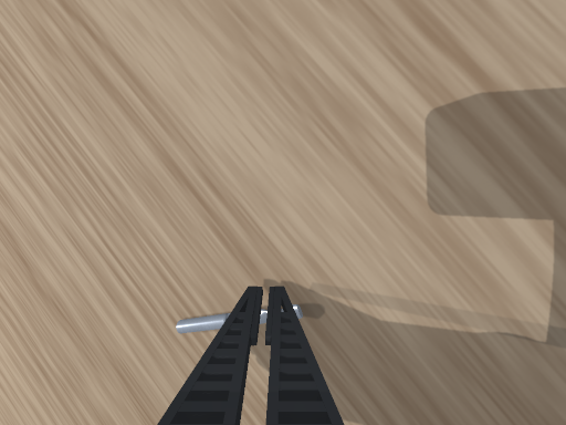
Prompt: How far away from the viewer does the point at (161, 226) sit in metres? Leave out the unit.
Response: 0.169

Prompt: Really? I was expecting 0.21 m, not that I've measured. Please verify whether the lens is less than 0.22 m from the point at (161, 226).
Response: Yes

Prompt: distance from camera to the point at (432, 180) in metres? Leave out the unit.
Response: 0.119

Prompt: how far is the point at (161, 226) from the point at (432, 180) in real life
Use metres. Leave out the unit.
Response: 0.134

